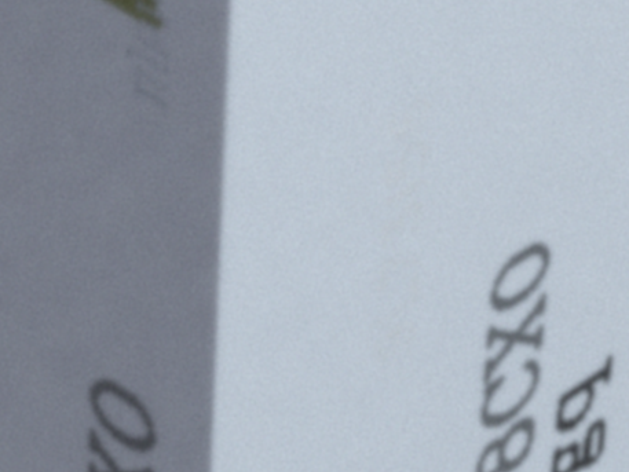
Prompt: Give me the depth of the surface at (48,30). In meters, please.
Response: roughly 0.39 m

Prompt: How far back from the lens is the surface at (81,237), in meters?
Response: roughly 0.399 m

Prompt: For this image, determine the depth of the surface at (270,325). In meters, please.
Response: roughly 0.397 m

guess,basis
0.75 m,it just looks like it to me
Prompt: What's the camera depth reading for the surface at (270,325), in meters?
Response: roughly 0.397 m

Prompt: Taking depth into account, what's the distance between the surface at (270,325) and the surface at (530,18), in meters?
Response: roughly 0.032 m

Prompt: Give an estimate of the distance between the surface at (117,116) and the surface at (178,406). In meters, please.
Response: roughly 0.025 m

